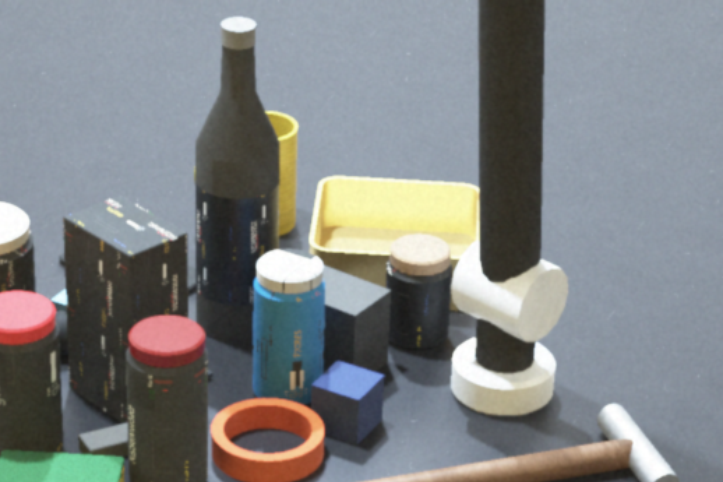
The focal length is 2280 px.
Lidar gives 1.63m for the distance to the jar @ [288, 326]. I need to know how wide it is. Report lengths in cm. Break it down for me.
Distance from the camera = 163.0 cm (your figure)
Edges: (255, 326), (323, 328)
Size in the image = √((323 − 255)² + (328 − 326)²) = 68 px
Physical size = distance from the camera × size in the image / focal length = 163.0 × 68 / 2280 = 4.9 cm
